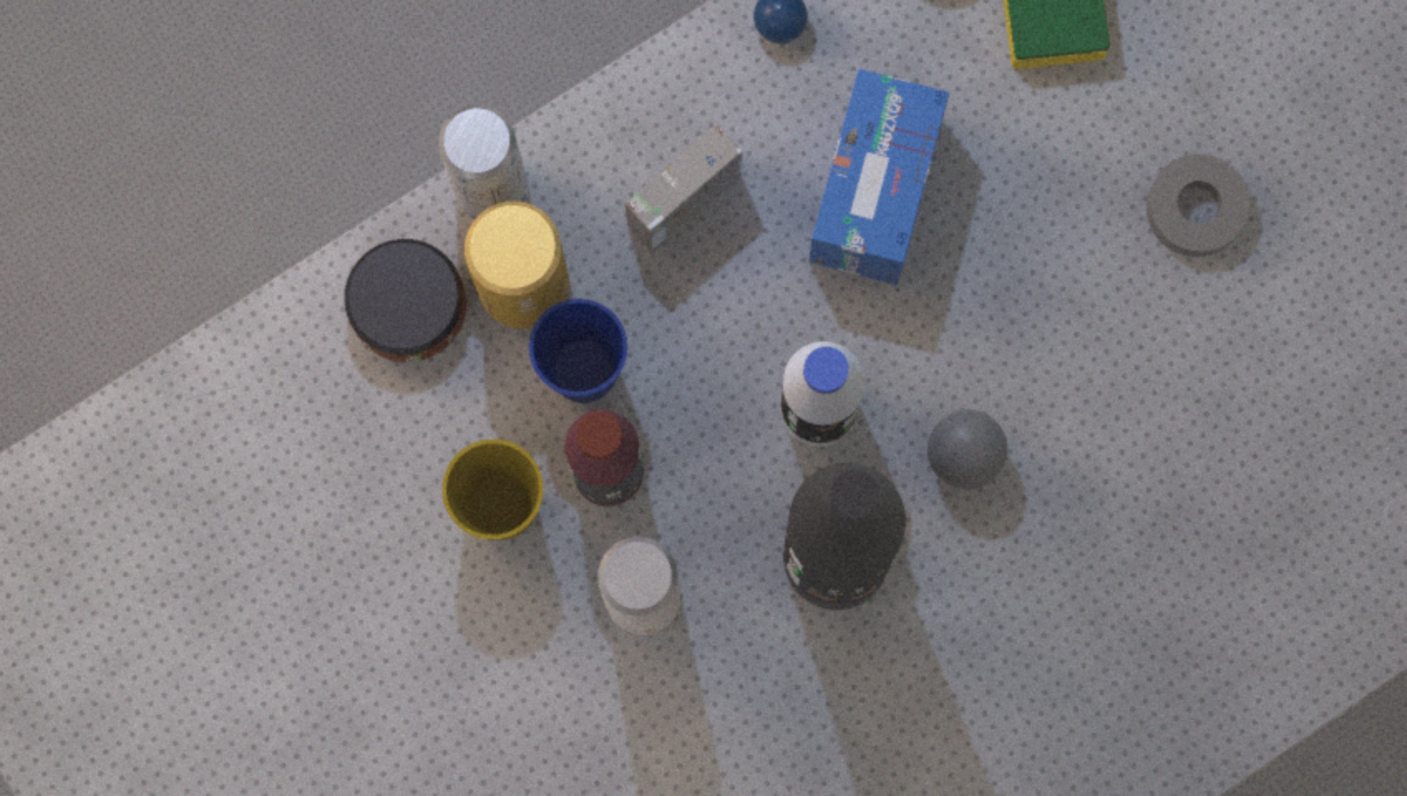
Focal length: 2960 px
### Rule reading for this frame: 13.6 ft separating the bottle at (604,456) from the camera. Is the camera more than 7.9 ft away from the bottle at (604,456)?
yep

